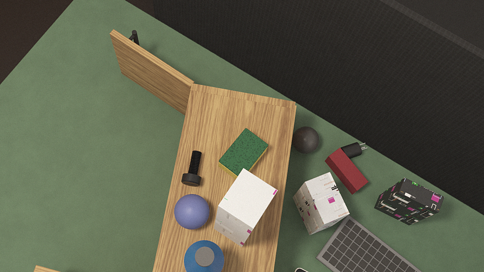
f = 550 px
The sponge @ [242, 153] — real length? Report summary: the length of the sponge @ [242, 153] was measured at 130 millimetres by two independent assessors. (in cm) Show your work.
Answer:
Real size = 13.0 cm (from the question)
There's nothing to calculate: the length is 13.0 cm.
